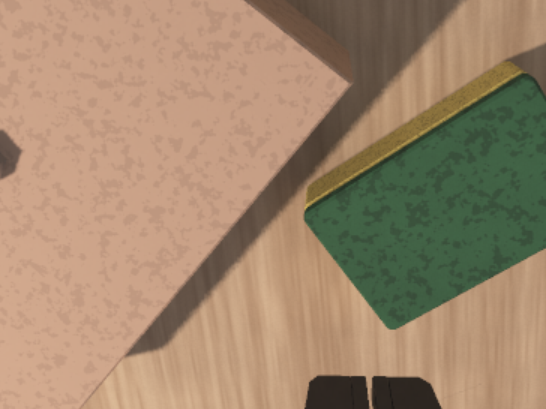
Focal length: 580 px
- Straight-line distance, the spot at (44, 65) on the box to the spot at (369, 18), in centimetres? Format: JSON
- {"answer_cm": 10.2}
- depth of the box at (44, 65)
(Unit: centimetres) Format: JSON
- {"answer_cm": 15.6}
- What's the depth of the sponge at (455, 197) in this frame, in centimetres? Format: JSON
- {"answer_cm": 18.5}
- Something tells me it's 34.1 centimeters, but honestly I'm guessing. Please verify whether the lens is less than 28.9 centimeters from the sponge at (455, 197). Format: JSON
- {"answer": true}
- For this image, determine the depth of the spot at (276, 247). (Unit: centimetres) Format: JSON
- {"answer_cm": 22.9}
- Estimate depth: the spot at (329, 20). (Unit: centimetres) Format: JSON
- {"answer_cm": 19.1}
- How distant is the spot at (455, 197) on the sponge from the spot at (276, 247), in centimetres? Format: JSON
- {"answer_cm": 7.5}
